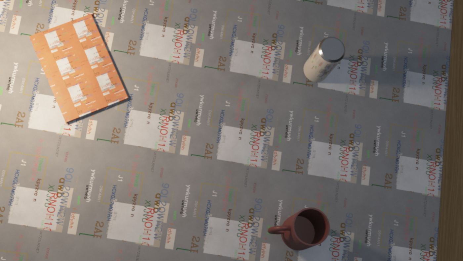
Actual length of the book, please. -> I'd say 0.19 m.
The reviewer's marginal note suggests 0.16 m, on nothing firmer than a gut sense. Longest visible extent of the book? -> It's about 0.19 m long.
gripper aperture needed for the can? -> Around 0.05 m, I'd say.
